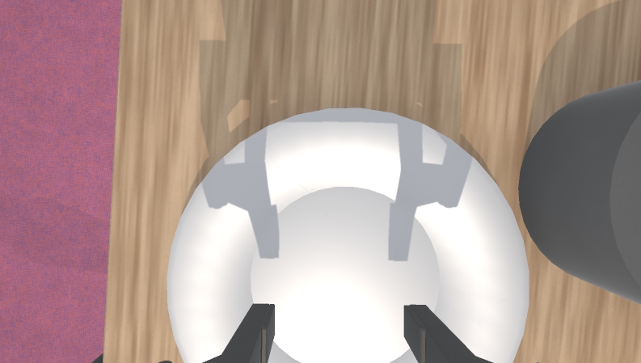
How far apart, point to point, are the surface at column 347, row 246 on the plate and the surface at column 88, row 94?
121.4 centimetres
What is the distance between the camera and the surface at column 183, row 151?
15.3 centimetres
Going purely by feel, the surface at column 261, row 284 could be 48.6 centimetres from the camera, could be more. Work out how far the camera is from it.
15.2 centimetres
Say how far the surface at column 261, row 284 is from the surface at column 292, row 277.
1.6 centimetres
